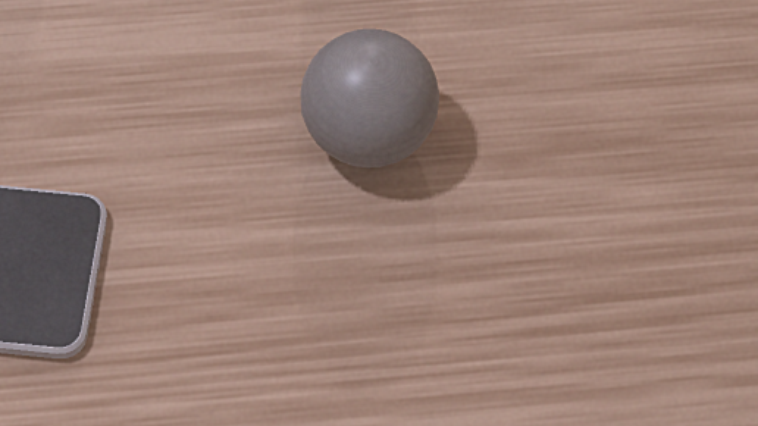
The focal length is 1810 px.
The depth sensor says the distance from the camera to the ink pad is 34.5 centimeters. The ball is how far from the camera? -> roughly 71.1 centimeters
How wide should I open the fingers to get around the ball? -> roughly 5.5 centimeters
